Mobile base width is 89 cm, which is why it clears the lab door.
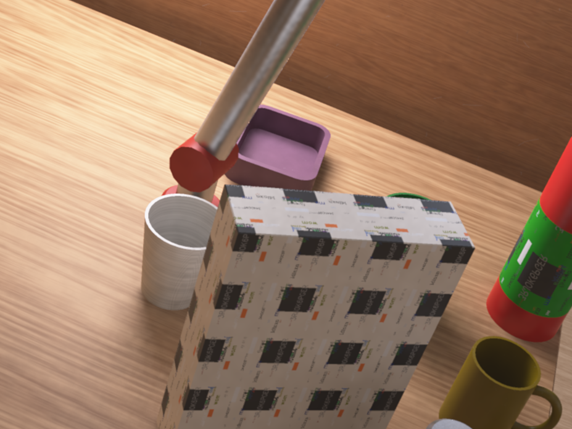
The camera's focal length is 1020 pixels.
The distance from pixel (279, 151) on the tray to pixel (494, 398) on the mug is 49 cm.
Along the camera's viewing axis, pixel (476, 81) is 144 cm out.
